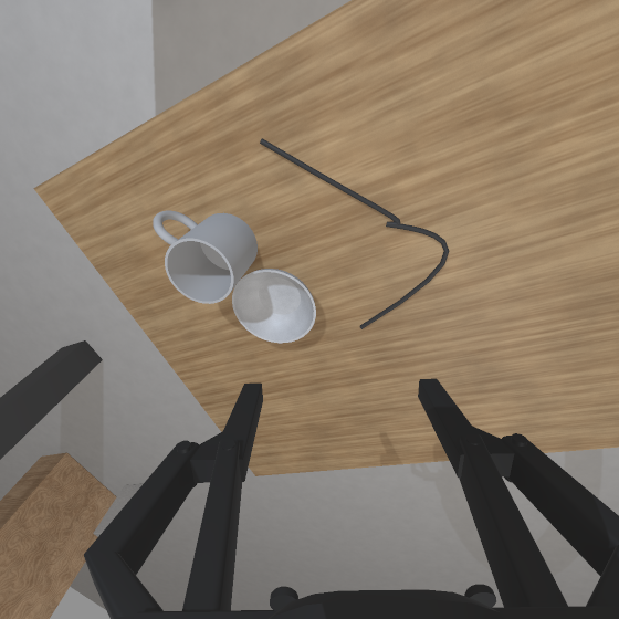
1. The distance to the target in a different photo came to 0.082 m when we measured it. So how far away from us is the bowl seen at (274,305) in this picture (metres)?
0.476 m
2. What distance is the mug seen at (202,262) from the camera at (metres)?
0.442 m
